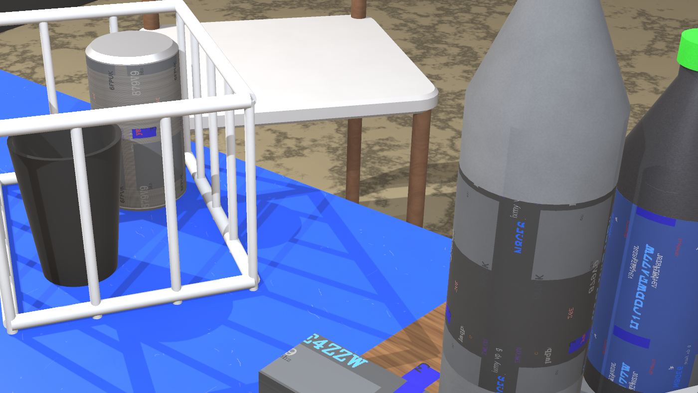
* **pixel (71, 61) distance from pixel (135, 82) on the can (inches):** 91
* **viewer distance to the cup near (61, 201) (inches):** 23
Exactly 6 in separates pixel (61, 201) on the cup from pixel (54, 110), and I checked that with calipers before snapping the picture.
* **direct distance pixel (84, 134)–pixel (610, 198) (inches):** 13
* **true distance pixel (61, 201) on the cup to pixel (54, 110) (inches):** 6
